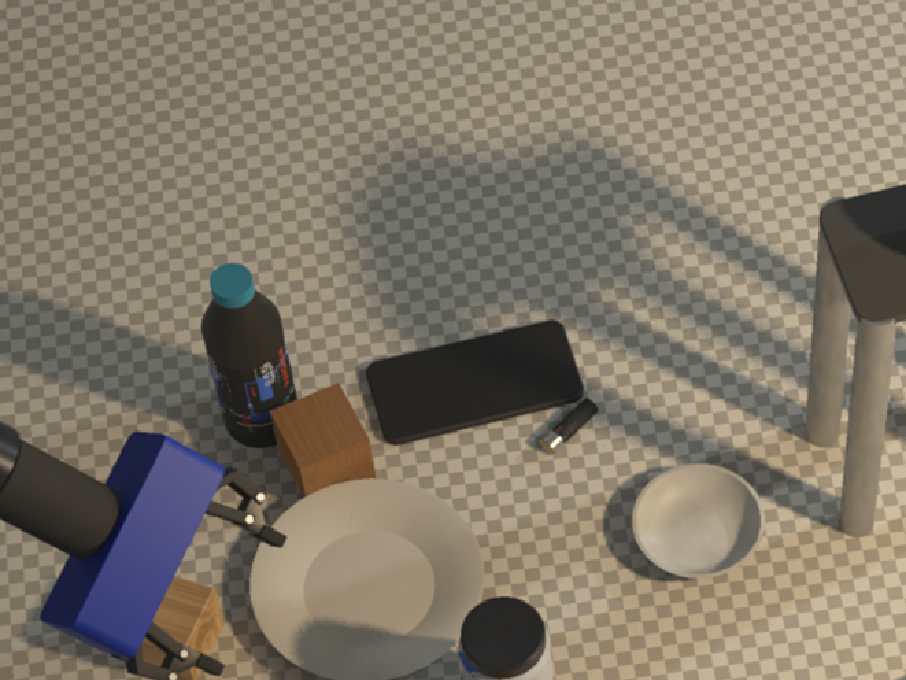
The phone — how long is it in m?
0.15

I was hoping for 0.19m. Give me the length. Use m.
0.15

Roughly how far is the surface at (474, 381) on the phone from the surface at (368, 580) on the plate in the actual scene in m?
0.18

